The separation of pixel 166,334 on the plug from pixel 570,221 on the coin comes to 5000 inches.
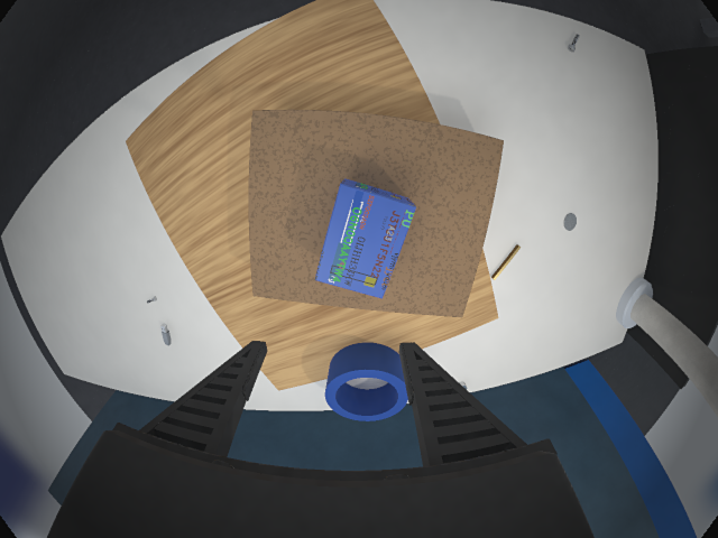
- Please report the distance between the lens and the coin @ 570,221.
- 9.9 inches.
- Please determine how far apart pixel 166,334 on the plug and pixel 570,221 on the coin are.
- Roughly 22.5 inches. The 5000 inches figure must have the wrong number or unit.
